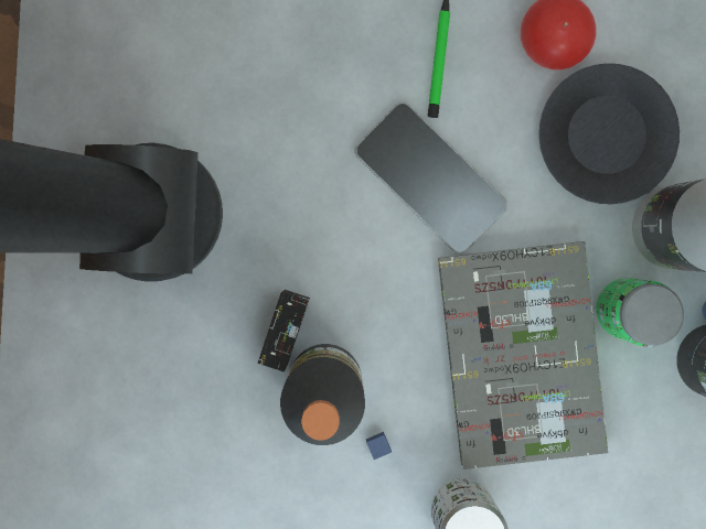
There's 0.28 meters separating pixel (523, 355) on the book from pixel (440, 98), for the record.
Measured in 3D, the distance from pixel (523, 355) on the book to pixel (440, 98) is 0.28 meters.
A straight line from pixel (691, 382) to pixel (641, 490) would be 0.13 meters long.
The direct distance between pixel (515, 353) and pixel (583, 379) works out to 0.07 meters.
